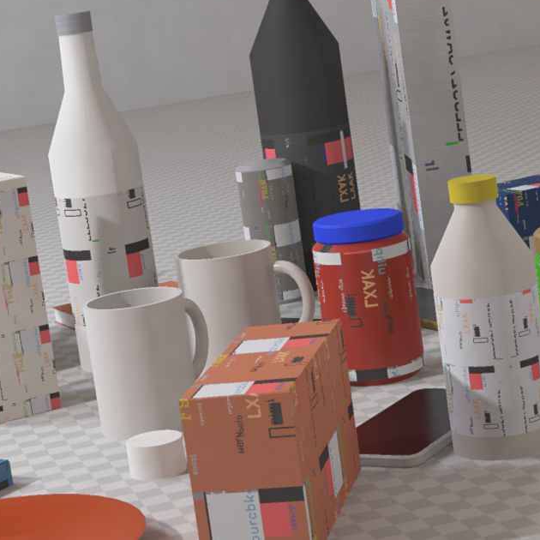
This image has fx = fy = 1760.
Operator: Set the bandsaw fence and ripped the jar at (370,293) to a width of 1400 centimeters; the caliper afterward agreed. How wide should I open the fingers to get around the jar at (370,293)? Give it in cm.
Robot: I think there's been a mix-up: it looks like 7 centimeters, not 1400 centimeters.
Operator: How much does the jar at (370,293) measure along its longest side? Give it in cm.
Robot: About 13 centimeters.
